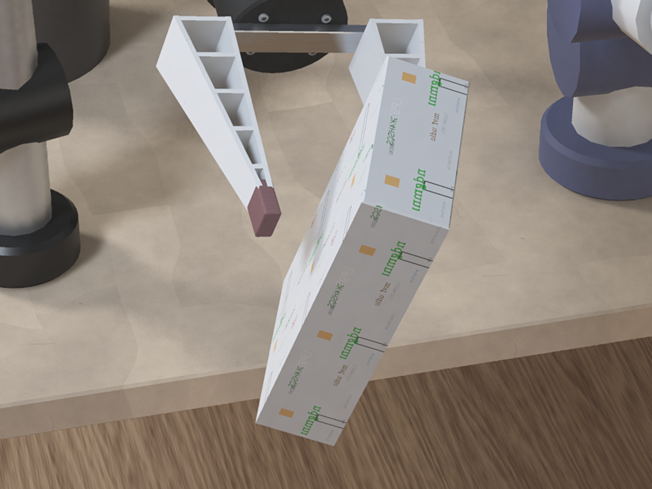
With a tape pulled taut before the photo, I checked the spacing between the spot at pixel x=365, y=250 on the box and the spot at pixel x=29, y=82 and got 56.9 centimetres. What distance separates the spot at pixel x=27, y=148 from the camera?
Roughly 153.4 centimetres

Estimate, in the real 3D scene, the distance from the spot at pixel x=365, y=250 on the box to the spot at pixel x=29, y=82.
56.9 centimetres

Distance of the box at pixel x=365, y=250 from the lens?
Roughly 99.5 centimetres

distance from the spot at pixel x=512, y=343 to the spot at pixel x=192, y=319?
Roughly 22.1 centimetres

